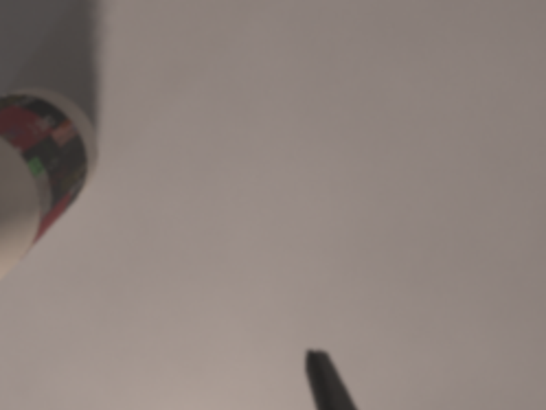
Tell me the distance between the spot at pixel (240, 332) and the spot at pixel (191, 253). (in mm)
37

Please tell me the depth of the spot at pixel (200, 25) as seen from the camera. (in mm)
234

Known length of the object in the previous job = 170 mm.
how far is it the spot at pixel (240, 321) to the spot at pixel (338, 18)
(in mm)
120

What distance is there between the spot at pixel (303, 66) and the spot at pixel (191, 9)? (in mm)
44

